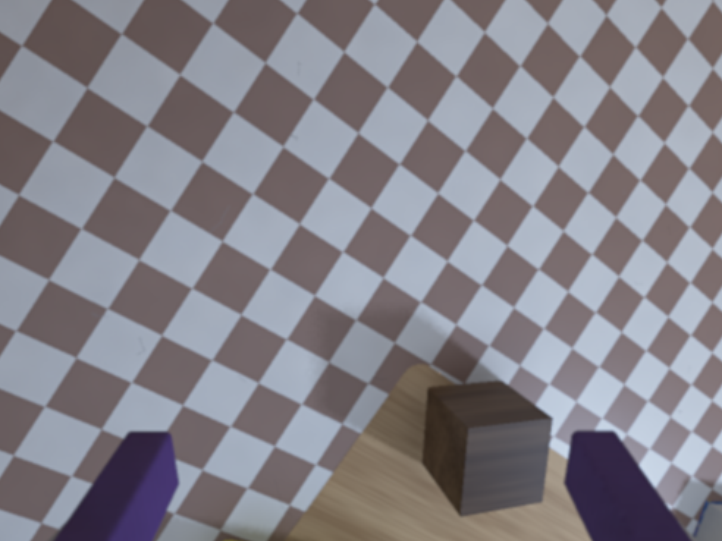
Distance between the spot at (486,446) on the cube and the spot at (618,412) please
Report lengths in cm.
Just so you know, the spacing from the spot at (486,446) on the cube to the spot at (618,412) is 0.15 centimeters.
That 0.15 centimeters doesn't fit this picture. I'd estimate 13 centimeters.
